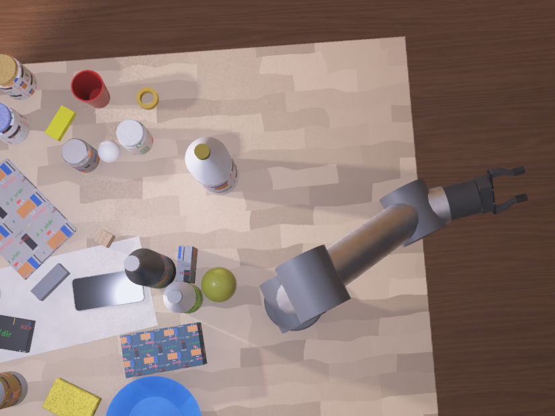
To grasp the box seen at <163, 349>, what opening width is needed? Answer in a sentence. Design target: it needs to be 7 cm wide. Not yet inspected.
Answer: The width across the box seen at <163, 349> works out to 9 cm.
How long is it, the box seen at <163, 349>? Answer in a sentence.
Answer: The true length of the box seen at <163, 349>, not its pixel size, is 18 cm.
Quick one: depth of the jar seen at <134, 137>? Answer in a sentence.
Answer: The jar seen at <134, 137> sits 201 cm from the camera.
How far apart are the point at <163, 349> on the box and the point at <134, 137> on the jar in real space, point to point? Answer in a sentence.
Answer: Between the point at <163, 349> on the box and the point at <134, 137> on the jar, the distance is 46 cm.
